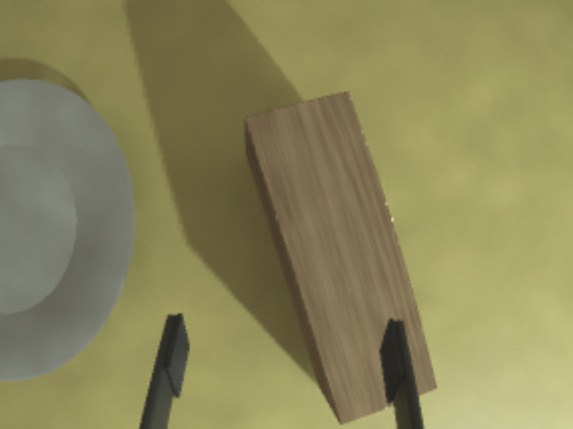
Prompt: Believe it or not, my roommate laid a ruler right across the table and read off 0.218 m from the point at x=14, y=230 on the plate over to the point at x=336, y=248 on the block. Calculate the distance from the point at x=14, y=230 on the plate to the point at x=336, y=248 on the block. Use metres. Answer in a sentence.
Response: Going straight from the point at x=14, y=230 on the plate to the point at x=336, y=248 on the block covers 0.218 meters.

